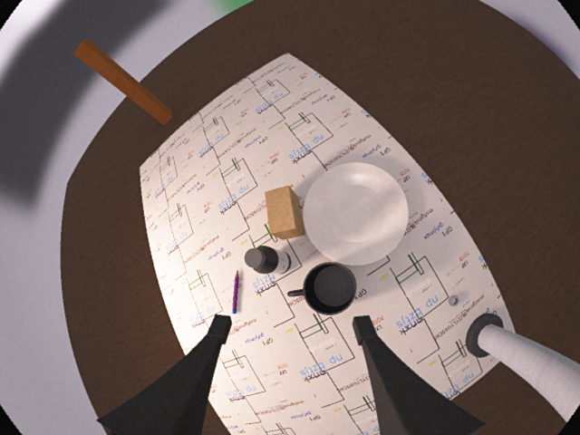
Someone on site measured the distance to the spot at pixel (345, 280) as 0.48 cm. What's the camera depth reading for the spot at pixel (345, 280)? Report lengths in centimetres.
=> 0.48 cm can't be right. It looks like about 37.4 cm.
